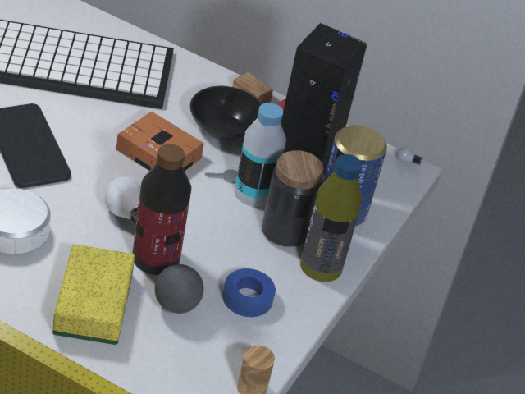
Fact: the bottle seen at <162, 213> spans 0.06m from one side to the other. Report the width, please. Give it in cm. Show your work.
True size ≈ 6.0 cm (from the question)
So the width is 6.0 cm.
